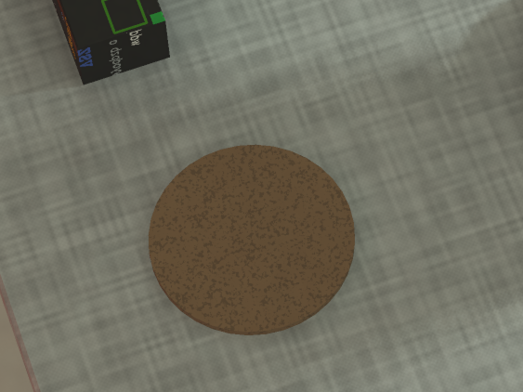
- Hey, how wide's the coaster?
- The width across the coaster works out to 0.1 m.
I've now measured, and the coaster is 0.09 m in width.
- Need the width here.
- The span of the coaster from edge to edge is 0.09 m.
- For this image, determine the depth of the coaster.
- The depth of the coaster is 1.49 m.
